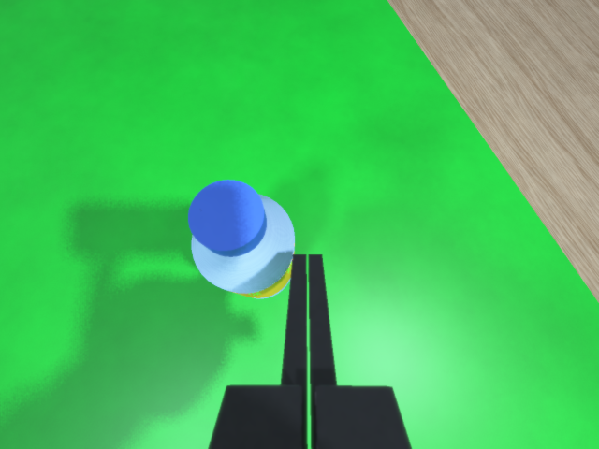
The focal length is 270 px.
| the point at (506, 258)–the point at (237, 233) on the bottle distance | 10 inches |
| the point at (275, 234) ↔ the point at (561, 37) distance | 82.5 inches |
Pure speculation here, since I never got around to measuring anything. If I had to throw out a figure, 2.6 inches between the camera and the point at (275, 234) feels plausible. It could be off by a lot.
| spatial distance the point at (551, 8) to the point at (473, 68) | 26.4 inches |
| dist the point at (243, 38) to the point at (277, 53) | 1.8 inches |
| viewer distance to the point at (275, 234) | 5.1 inches |
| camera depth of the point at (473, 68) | 51.9 inches |
